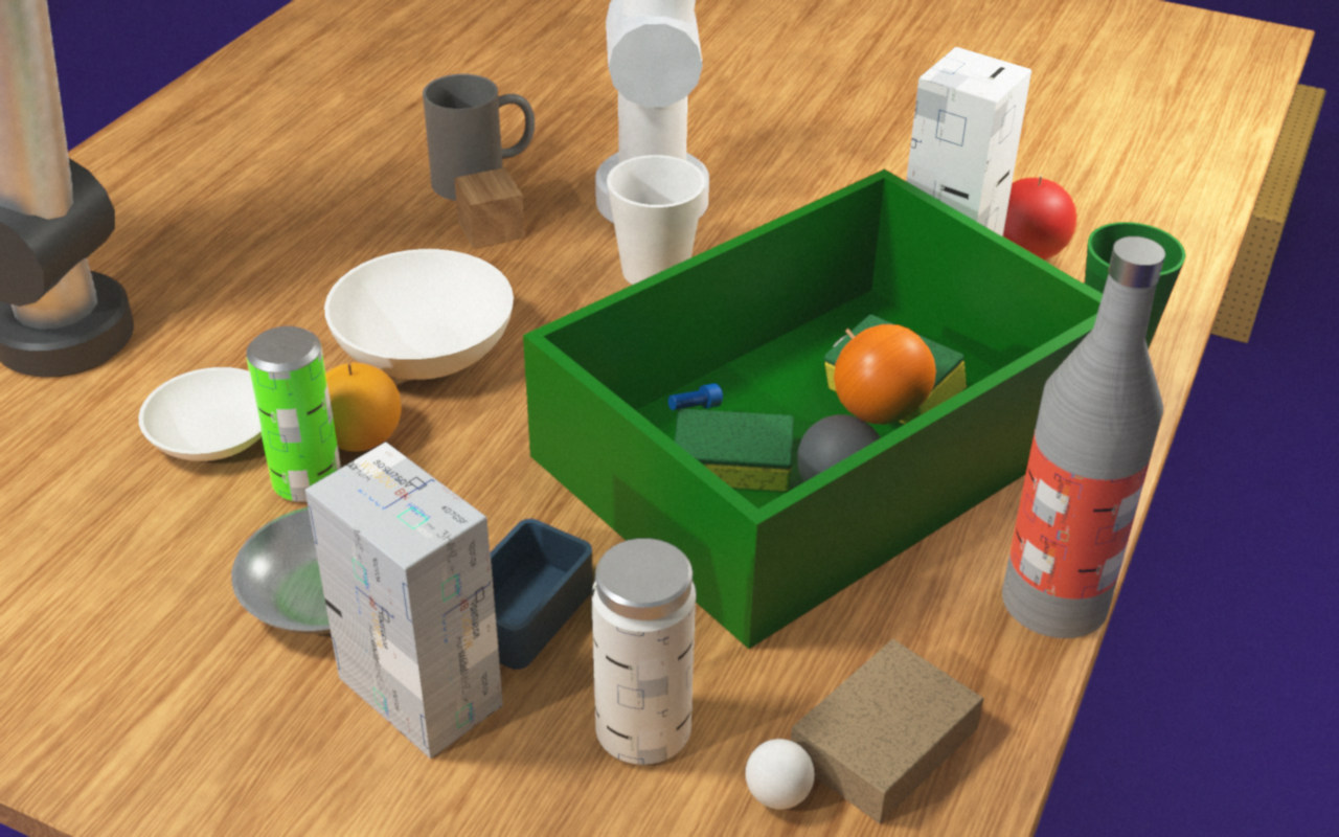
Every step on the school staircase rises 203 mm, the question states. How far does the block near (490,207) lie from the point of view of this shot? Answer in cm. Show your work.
True size ≈ 6.2 cm
Opposite edges: (457, 214), (522, 201)
Size in pixels = √((522 − 457)² + (214 − 201)²) = 66 px
Focal length ≈ 1600 px
Depth = focal length × true size ÷ size in pixels = 1600 × 6.2 ÷ 66 = 150.3 cm
